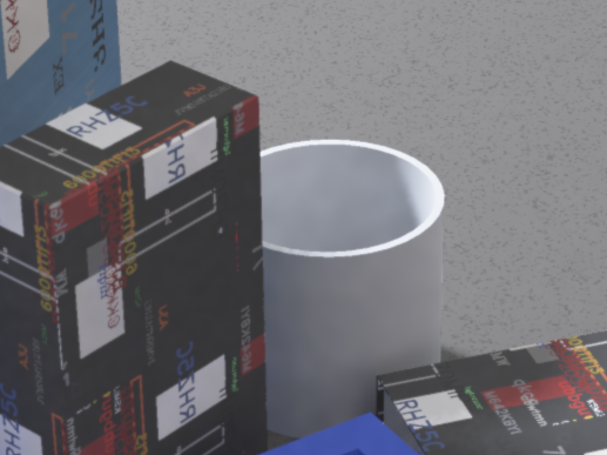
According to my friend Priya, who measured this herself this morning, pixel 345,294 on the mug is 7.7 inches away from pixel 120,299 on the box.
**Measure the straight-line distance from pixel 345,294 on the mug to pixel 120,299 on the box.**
The vector from pixel 345,294 on the mug to pixel 120,299 on the box has a length of 7.7 inches.

